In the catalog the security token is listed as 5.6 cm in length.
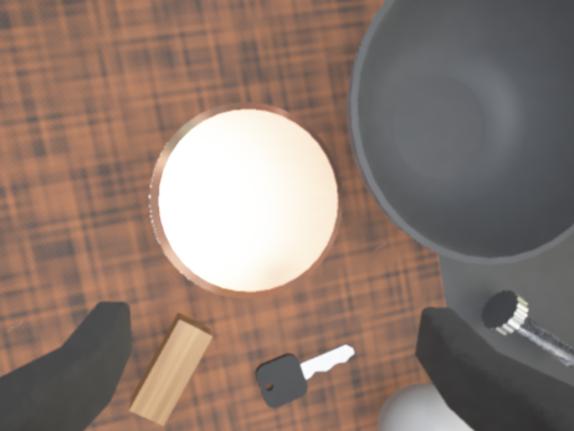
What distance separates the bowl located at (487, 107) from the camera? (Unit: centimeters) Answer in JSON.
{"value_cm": 27}
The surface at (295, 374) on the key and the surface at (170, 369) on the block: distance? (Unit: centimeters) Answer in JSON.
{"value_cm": 6.5}
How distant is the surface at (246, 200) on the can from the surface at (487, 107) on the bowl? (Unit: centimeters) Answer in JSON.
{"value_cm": 14.9}
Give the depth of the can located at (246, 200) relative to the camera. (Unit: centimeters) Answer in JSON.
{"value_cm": 20.5}
